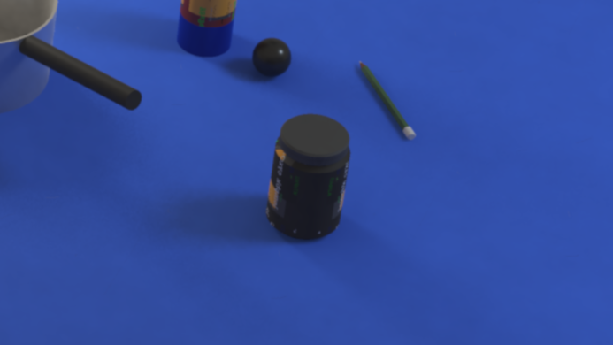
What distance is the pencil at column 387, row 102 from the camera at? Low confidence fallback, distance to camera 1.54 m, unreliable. 3.61 m
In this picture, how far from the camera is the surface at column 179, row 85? 3.6 m
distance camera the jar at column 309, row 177 3.37 m
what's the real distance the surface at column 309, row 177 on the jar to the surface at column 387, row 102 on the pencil 0.27 m
